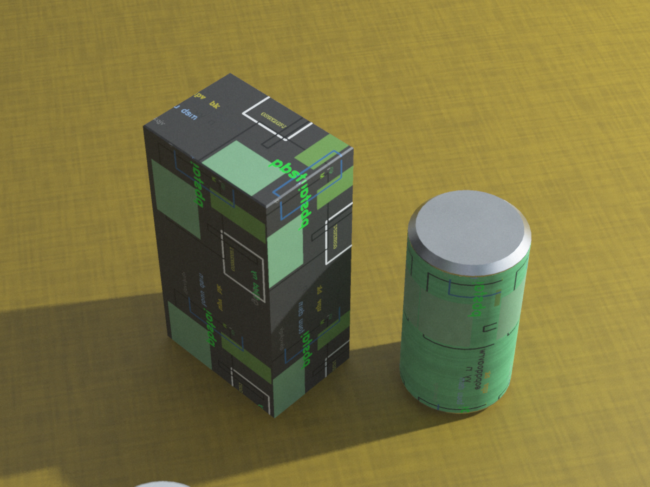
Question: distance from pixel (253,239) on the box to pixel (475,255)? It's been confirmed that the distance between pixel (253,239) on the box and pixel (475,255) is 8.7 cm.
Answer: I get 8.7 cm.

